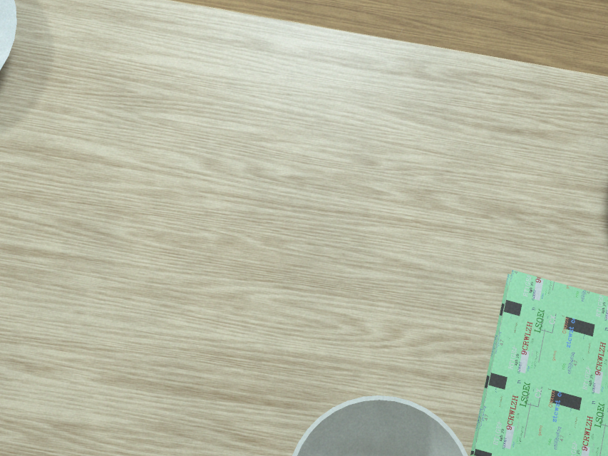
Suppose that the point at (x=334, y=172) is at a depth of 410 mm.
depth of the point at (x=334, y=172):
410 mm
